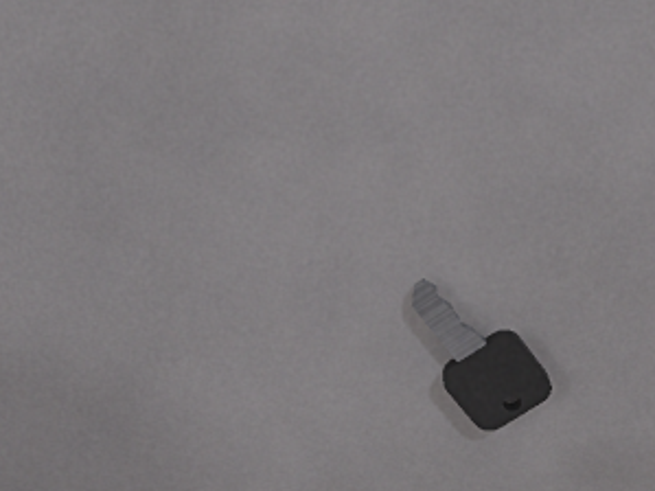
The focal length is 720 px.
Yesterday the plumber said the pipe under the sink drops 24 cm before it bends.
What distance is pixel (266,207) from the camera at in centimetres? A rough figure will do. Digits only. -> 14
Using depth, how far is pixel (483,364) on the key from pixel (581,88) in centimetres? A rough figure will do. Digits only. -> 6
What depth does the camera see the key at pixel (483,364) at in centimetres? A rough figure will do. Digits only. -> 15
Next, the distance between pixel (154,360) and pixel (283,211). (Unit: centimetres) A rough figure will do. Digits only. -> 4
